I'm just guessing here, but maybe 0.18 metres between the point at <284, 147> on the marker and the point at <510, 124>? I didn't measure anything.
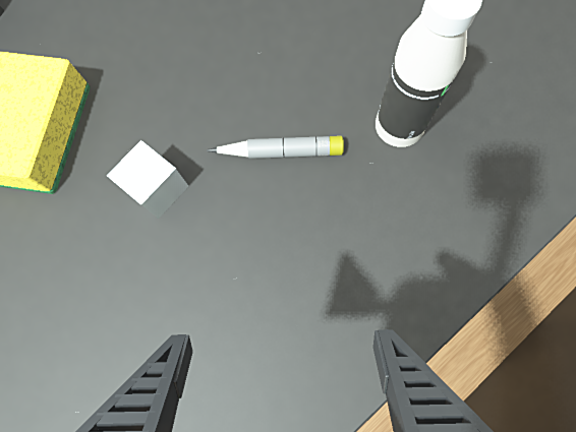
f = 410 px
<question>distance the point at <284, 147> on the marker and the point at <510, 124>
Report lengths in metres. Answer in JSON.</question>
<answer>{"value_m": 0.2}</answer>
